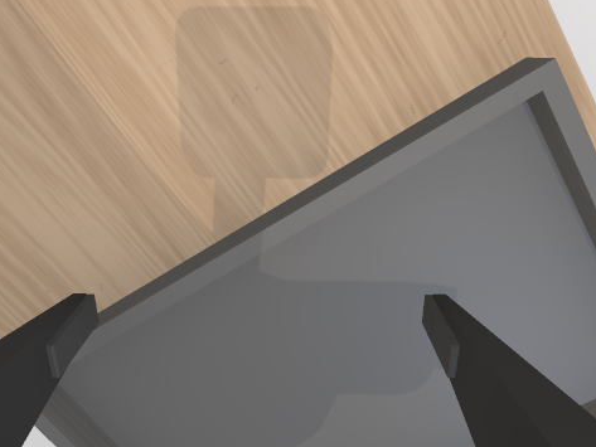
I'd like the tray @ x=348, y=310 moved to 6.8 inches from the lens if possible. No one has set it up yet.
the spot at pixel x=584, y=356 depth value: 6.1 inches
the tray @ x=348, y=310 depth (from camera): 5.8 inches
